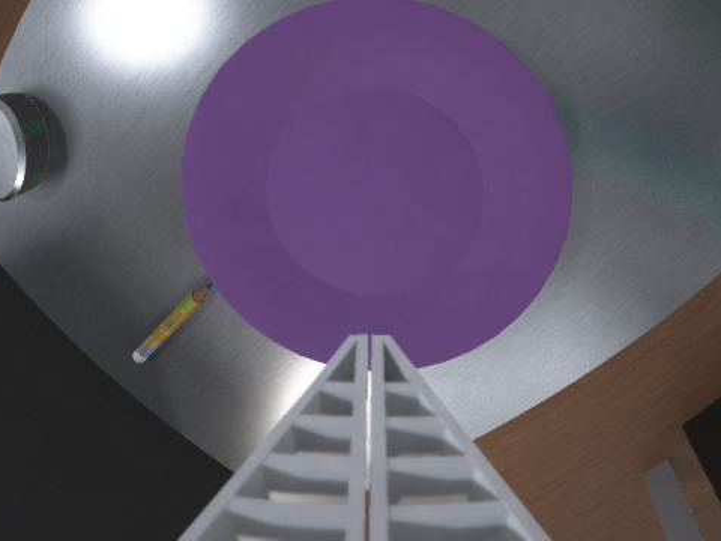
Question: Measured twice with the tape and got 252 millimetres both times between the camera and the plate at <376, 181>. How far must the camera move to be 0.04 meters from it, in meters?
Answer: 0.212 meters.

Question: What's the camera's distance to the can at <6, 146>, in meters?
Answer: Roughly 0.228 meters.

